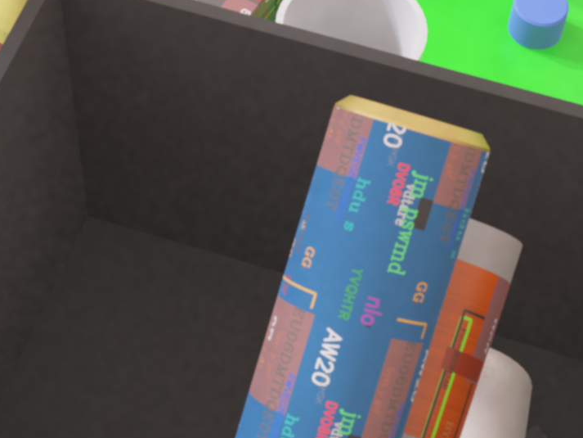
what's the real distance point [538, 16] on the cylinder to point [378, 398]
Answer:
35 cm
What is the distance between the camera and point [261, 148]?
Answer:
63 cm
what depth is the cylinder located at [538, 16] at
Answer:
78 cm
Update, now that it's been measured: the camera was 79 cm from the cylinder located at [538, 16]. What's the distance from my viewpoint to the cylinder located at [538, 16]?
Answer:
79 cm
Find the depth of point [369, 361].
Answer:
49 cm
